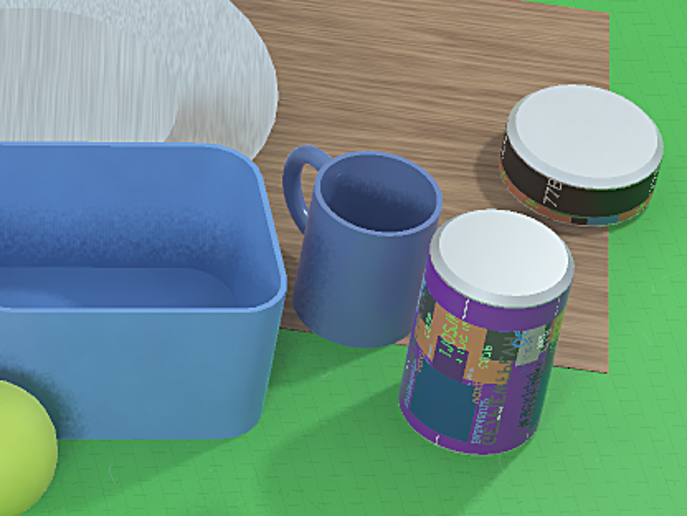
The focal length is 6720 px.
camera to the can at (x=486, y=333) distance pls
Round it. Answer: 11 ft
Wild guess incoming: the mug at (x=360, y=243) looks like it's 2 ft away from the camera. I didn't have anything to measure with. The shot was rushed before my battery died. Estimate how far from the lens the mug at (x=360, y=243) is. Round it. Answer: 11 ft
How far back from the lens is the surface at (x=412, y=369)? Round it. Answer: 11 ft
